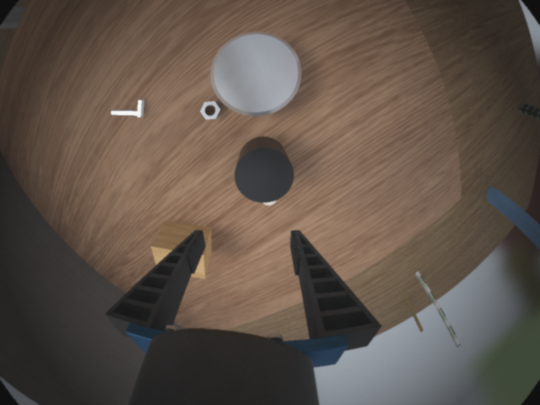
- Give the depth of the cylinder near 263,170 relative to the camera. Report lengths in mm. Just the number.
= 186
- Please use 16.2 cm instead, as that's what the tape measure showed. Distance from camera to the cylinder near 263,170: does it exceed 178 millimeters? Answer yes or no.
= No.
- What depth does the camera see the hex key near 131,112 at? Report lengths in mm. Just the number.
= 159
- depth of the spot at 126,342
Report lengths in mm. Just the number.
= 289
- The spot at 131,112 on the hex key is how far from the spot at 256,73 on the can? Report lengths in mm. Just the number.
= 135
